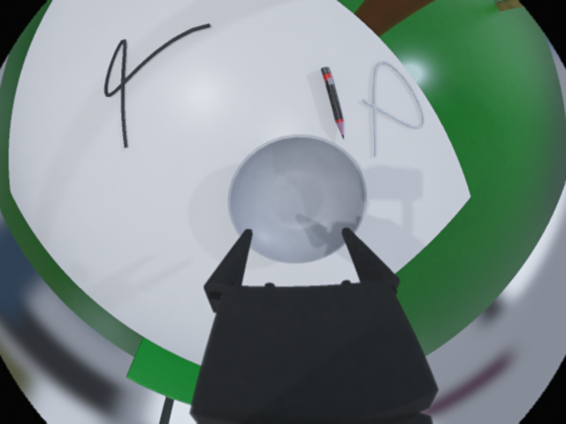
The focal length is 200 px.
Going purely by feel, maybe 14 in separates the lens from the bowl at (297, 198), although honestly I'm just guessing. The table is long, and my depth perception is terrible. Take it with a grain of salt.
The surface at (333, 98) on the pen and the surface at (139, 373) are 62.6 in apart.
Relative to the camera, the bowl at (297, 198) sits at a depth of 9.8 in.
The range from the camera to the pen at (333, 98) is 7.5 in.
